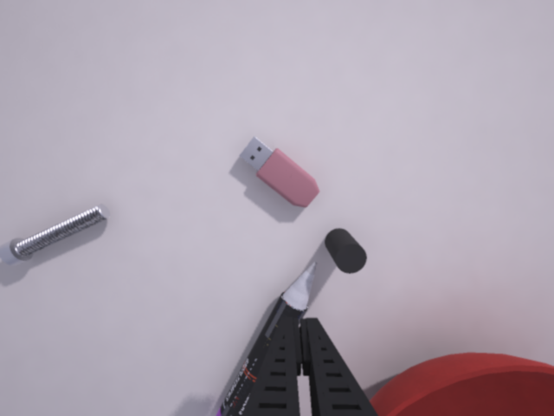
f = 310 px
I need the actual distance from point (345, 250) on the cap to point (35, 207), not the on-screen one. About 156 mm.
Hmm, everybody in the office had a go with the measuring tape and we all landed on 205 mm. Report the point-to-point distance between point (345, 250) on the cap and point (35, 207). It's 205 mm, as stated.
